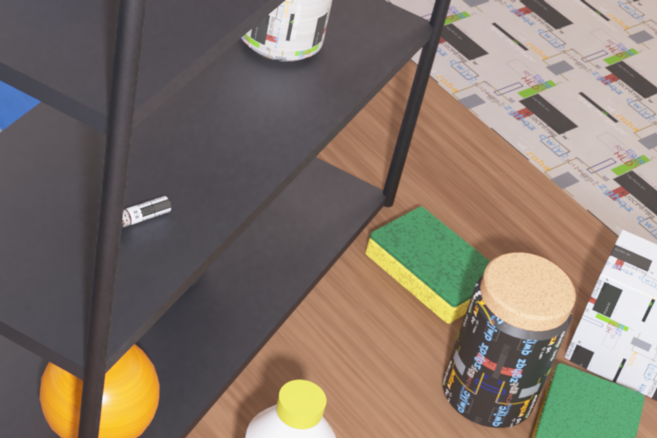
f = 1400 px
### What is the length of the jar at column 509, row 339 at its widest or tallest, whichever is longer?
139 mm

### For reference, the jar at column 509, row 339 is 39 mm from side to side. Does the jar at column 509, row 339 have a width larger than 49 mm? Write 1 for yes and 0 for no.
0

